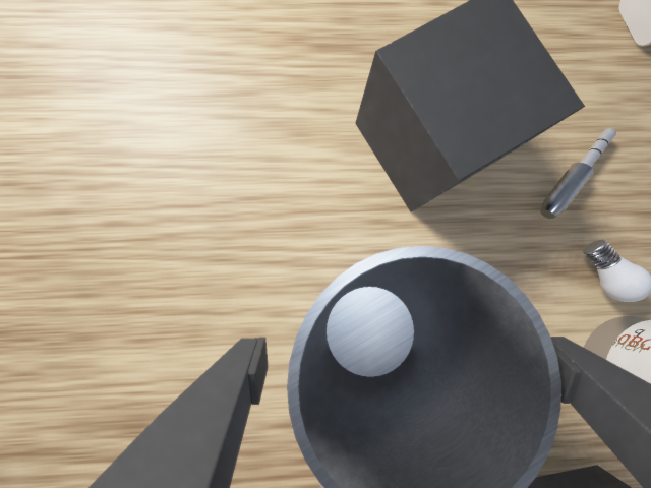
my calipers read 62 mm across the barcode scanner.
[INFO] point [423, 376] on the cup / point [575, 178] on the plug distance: 137 mm.
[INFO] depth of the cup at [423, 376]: 146 mm.
